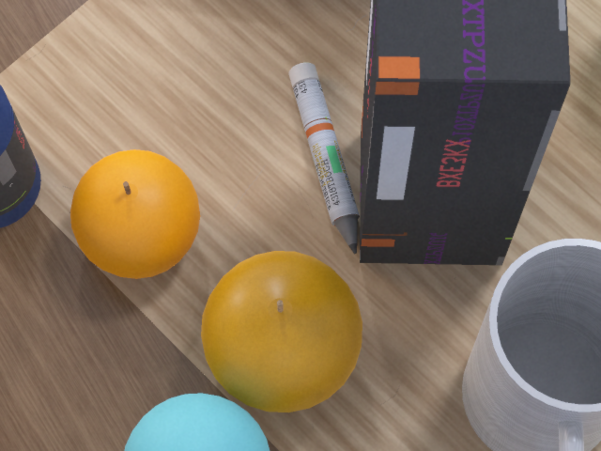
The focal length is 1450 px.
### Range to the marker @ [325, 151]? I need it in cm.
72 centimeters

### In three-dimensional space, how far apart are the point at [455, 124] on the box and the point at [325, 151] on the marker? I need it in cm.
16.9 centimeters

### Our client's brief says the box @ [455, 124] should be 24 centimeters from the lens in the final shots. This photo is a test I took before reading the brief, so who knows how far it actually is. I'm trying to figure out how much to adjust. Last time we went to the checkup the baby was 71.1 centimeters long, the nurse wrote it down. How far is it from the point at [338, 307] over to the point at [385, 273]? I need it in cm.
7.4 centimeters

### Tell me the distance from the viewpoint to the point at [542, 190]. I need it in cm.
72.7 centimeters

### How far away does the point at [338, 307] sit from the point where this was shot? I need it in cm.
64.4 centimeters

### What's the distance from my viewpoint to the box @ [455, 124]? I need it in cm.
55.8 centimeters

